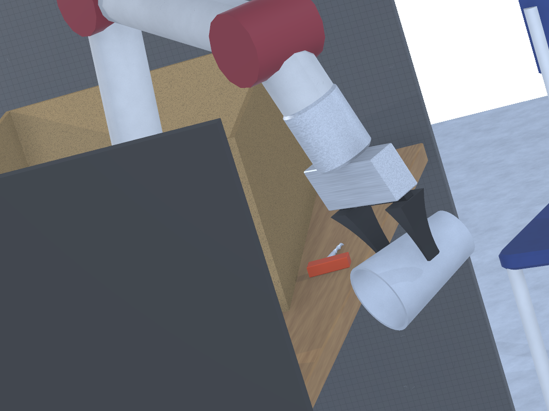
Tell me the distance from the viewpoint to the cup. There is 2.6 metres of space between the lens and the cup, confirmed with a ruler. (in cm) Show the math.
Depth = 260.0 cm (given)
Answer: 260.0 cm
